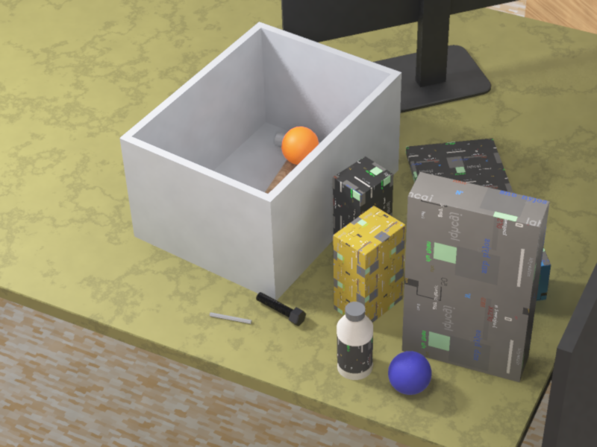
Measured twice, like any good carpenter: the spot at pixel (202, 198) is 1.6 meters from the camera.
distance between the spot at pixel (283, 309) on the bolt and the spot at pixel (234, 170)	0.3 meters
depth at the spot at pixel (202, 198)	1.6 meters
